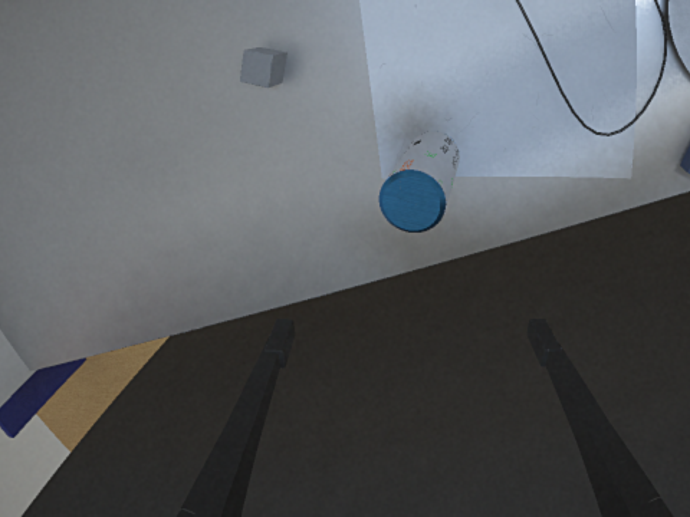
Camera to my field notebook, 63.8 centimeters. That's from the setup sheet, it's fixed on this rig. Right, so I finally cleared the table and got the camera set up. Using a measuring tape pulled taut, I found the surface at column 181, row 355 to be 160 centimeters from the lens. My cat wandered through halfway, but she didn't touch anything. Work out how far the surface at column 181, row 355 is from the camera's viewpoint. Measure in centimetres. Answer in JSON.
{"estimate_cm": 160}

